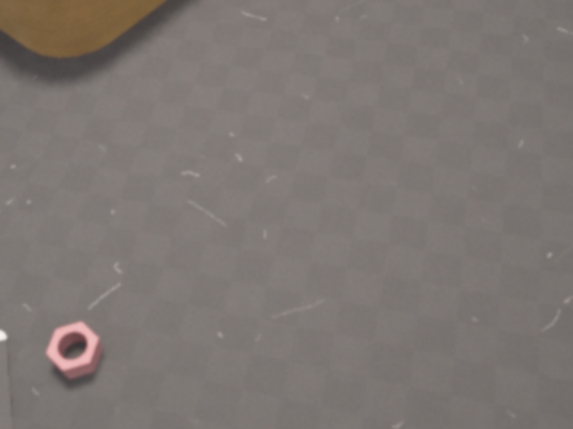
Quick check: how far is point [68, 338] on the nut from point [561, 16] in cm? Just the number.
21.2
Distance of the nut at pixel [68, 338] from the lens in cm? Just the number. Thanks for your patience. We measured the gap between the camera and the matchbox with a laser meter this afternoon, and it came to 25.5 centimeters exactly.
20.4
